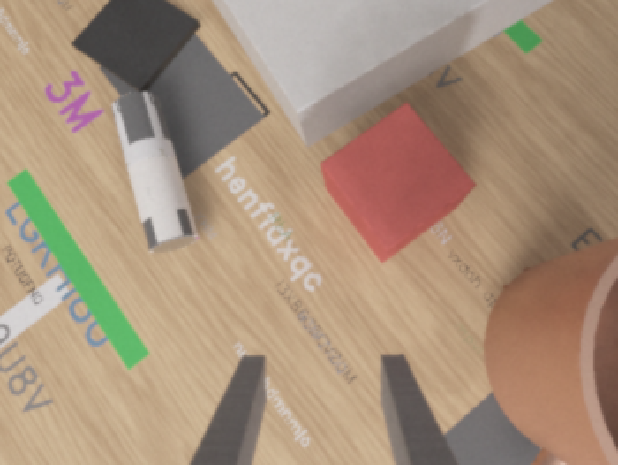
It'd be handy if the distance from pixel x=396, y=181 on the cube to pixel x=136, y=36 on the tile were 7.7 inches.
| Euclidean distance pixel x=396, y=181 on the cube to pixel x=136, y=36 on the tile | 6 inches. |
